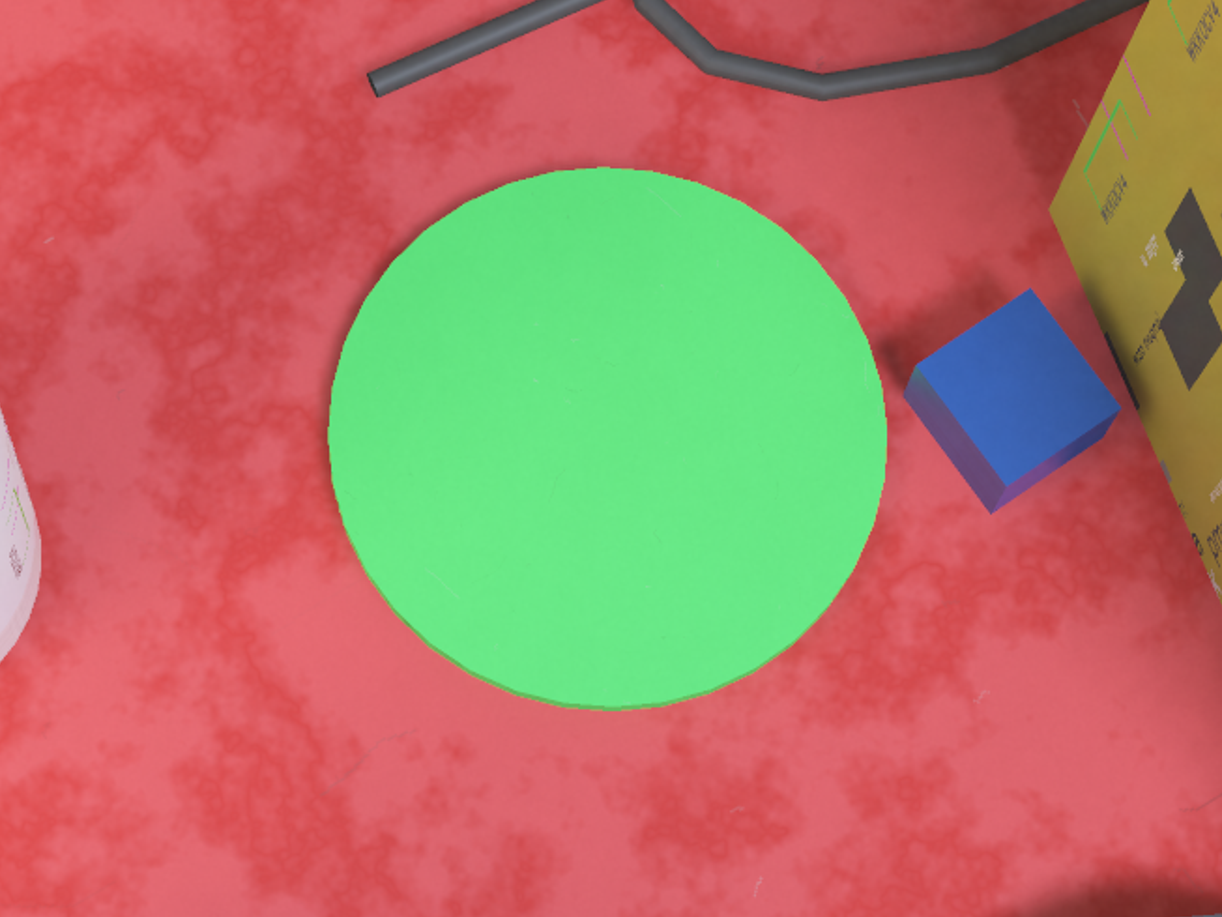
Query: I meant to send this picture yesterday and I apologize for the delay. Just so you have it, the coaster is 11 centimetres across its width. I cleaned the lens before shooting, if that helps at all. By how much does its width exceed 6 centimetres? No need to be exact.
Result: 5 centimetres
